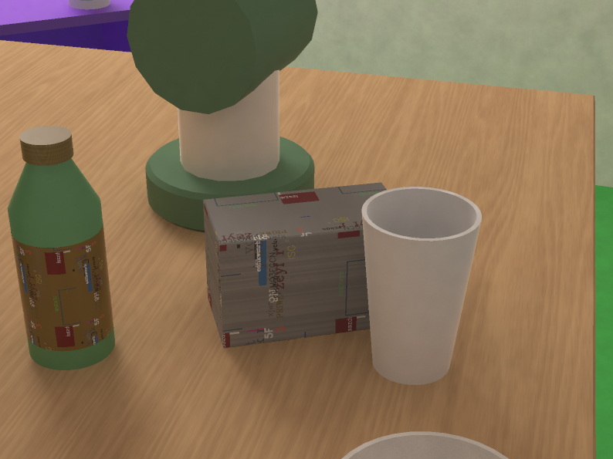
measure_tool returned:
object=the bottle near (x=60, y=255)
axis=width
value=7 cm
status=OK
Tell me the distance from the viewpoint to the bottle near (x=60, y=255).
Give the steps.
Real span: about 7.0 cm, as given
Endpoints: (14, 254), (104, 241)
Apparent span = sqrt((104 - 14)^2 + (254 - 241)^2) = 91 px
Focal length: about 1040 px
Distance from the camera = focal length * real span / apparent span = 1040 * 7.0 / 91 = 80.0 cm
